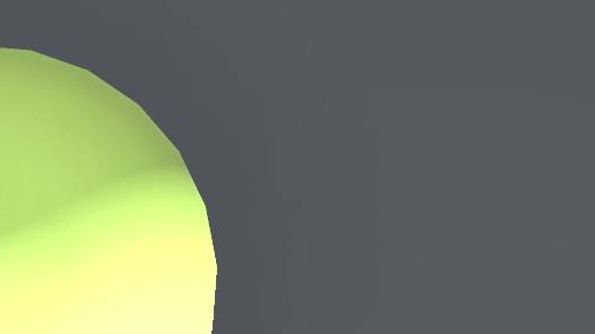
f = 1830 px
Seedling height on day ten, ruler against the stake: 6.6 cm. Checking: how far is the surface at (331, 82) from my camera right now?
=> Looks like 28.7 cm.
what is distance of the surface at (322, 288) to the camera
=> Roughly 28.2 cm from the viewpoint.
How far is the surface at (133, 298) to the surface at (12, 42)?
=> It's about 7.3 cm.
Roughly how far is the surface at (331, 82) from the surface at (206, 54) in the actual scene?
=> About 2 cm.
